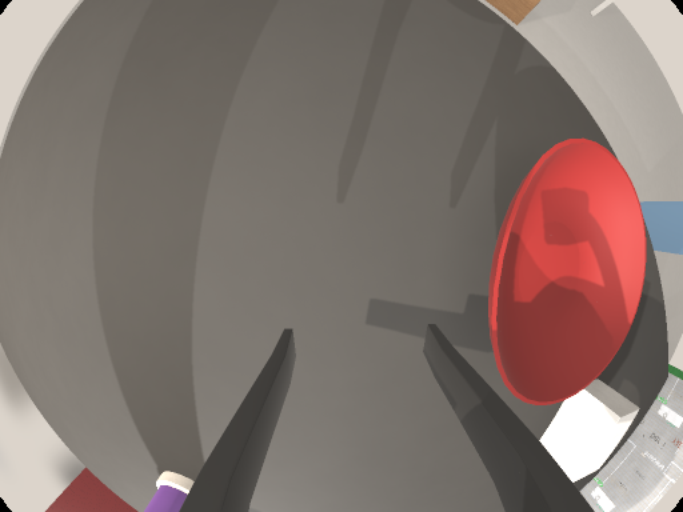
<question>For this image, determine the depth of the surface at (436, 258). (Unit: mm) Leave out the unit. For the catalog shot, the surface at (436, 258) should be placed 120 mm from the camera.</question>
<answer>162</answer>
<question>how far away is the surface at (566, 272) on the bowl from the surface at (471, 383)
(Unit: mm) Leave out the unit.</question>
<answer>167</answer>
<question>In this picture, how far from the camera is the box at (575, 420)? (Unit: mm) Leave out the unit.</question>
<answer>151</answer>
